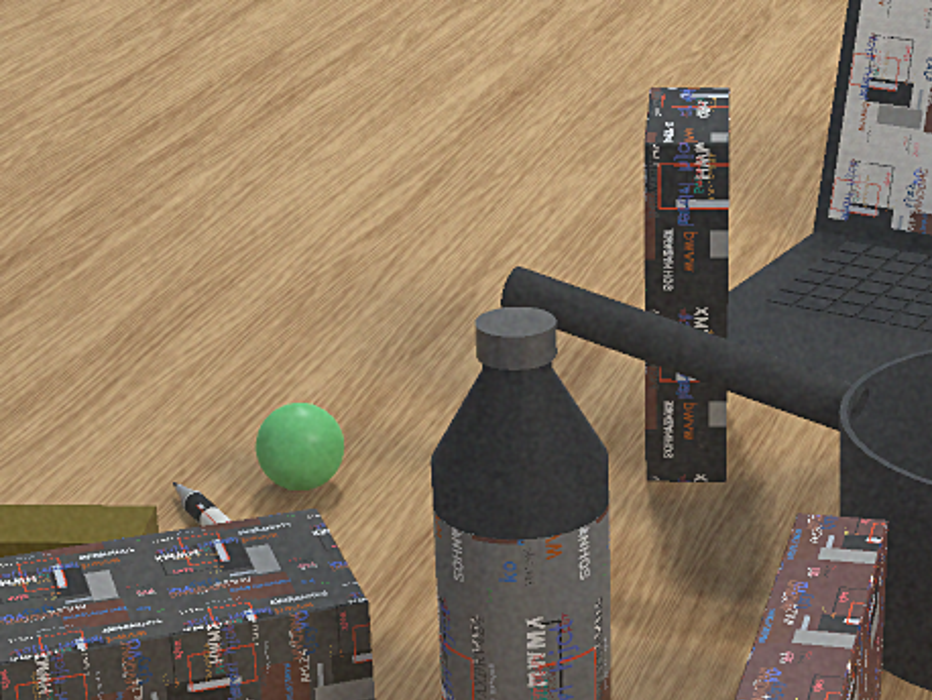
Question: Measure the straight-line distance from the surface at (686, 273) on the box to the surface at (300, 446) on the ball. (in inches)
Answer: 7.9 in

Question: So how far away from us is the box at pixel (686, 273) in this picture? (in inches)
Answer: 44.7 in

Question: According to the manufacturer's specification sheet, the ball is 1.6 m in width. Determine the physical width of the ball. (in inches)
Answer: I think there's been a mix-up: it looks like 1.6 in, not 1.6 m.

